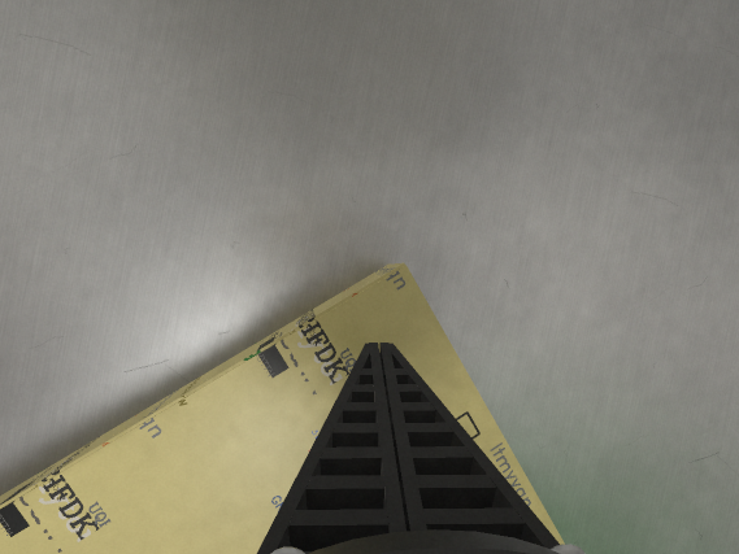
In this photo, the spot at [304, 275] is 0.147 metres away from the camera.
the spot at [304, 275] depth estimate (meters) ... 0.147
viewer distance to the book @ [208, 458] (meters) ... 0.118
